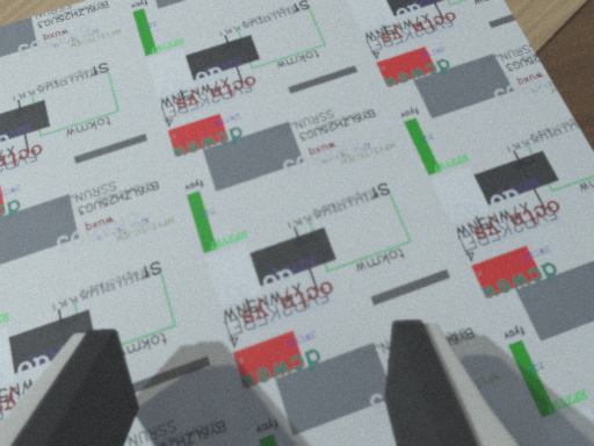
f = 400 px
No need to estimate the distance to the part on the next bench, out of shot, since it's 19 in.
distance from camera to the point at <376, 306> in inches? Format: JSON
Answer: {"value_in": 4.4}
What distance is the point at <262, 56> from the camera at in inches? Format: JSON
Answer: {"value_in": 5.2}
